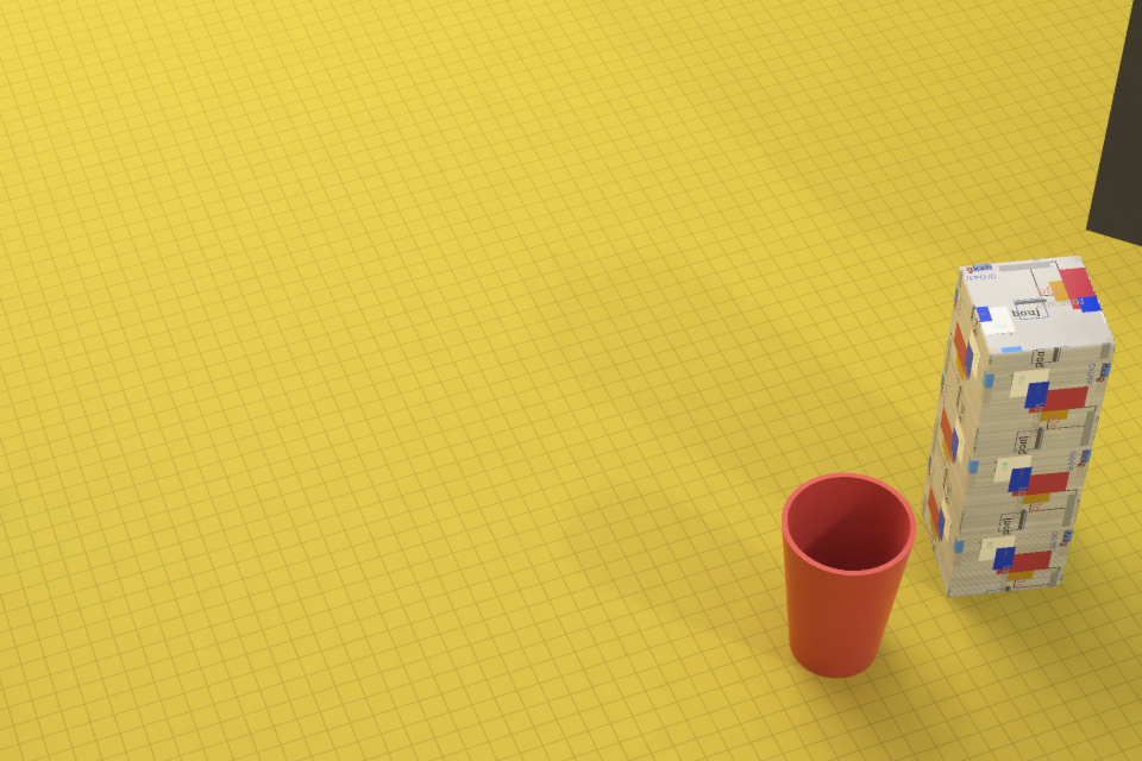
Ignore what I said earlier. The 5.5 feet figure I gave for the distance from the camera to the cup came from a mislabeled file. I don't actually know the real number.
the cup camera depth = 4.3 feet.
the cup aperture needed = 0.2 feet.
